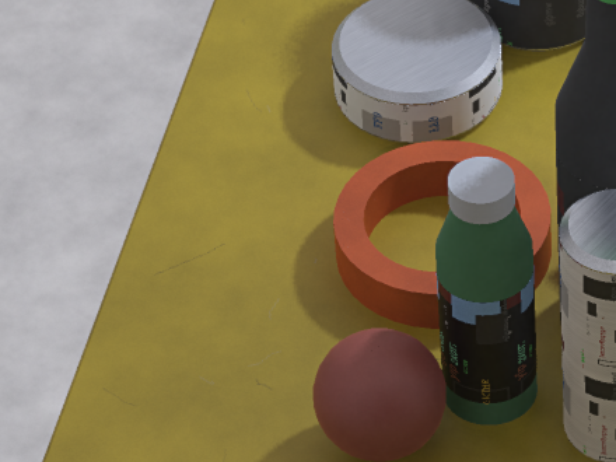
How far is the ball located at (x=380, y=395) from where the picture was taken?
About 1.82 m
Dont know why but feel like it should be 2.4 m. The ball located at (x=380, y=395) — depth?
About 1.82 m
